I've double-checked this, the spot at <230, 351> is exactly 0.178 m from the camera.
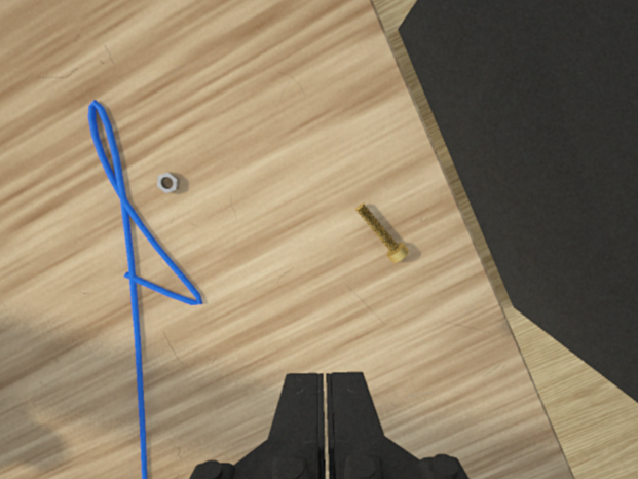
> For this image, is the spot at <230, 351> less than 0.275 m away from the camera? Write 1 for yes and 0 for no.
1
